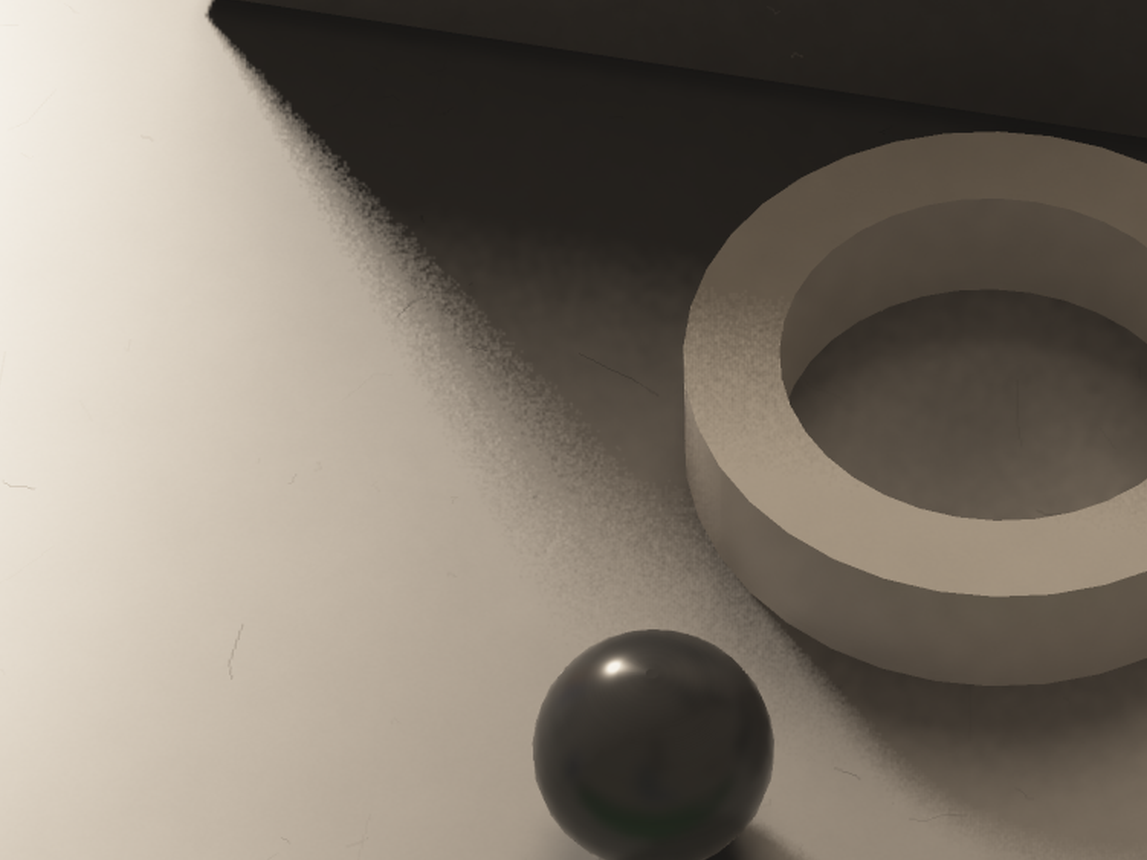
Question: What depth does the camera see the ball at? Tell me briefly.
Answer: Maybe 89.1 centimeters.

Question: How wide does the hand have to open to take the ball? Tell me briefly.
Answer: I'd estimate 3.9 centimeters.

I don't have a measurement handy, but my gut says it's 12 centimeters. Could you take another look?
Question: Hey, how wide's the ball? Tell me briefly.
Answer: I'd estimate 3.9 centimeters.

